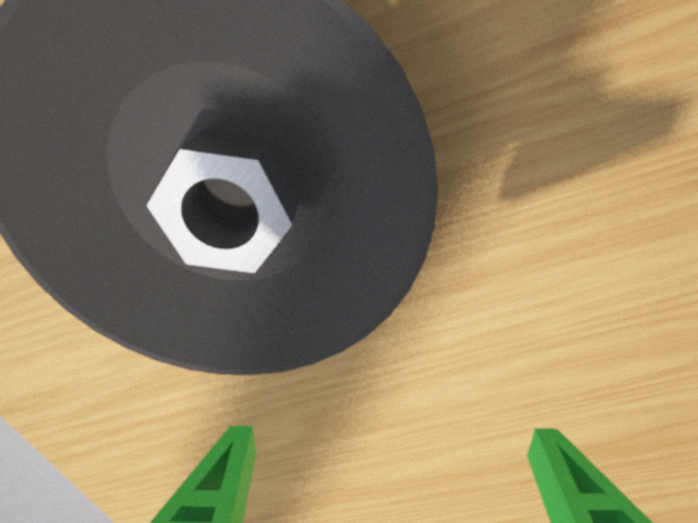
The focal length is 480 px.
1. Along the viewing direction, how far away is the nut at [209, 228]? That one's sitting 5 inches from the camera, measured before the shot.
5 inches
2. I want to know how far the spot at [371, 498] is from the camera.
8 inches
